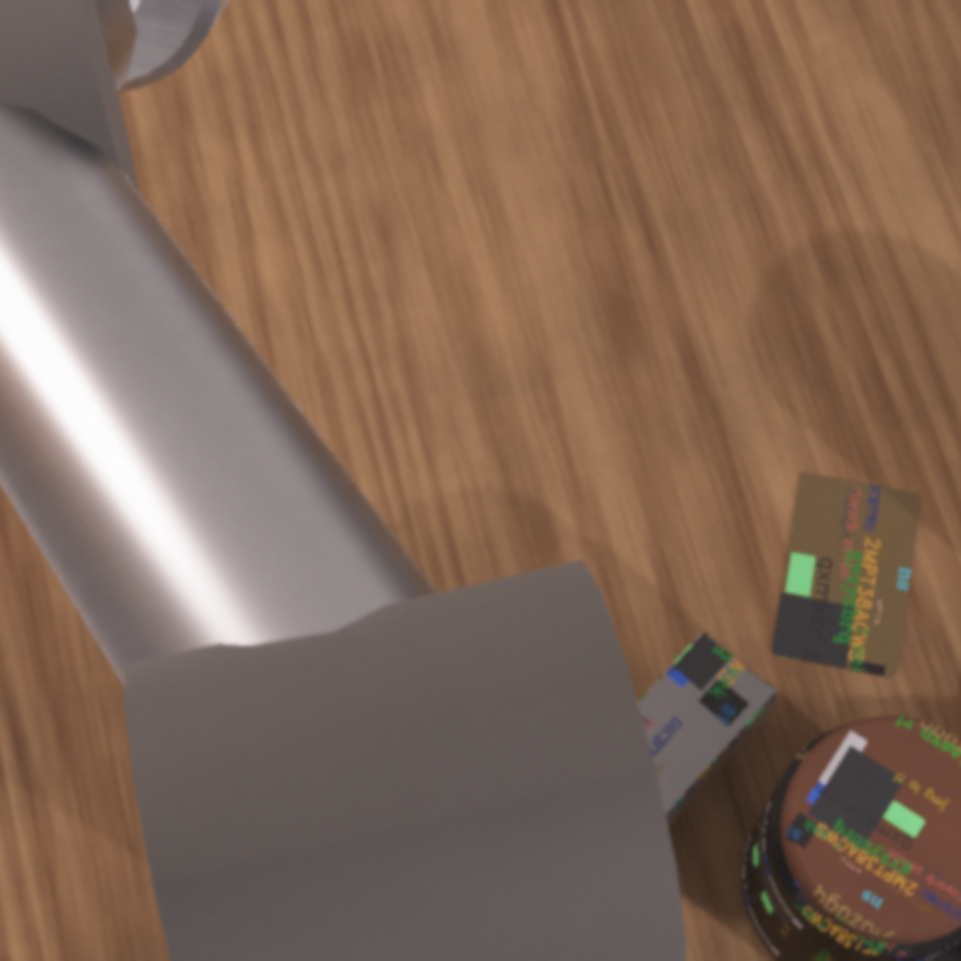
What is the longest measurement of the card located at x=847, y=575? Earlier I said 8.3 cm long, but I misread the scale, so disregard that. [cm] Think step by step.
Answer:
Distance from the camera ≈ 91.5 cm
Edge pixels: (833, 666), (863, 482)
Apparent size = √((863 - 833)² + (666 - 482)²) = 186 px
Focal length ≈ 2100 px
True size = distance from the camera × apparent size / focal length = 91.5 × 186 / 2100 = 8.1 cm
